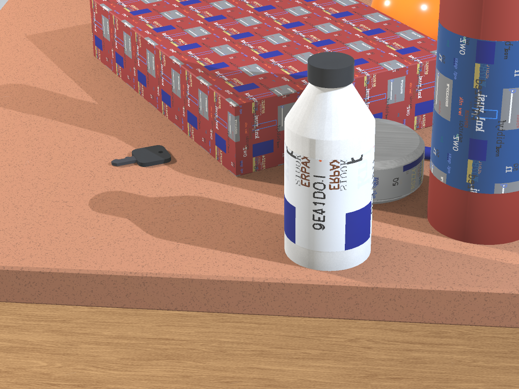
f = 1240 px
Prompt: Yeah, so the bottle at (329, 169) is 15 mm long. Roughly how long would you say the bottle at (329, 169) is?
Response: About 15 centimeters, going by the photo. Is 15 mm a typo?

